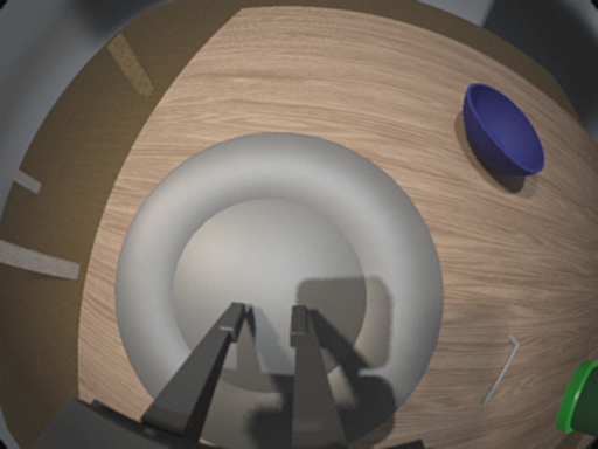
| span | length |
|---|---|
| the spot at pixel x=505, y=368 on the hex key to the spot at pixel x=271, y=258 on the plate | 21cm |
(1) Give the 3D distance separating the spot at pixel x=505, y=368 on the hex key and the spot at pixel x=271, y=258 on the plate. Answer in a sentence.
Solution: Between the spot at pixel x=505, y=368 on the hex key and the spot at pixel x=271, y=258 on the plate, the distance is 21cm.
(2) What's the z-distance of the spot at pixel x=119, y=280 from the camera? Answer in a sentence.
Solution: Along the camera's viewing axis, the spot at pixel x=119, y=280 is 12.4cm out.
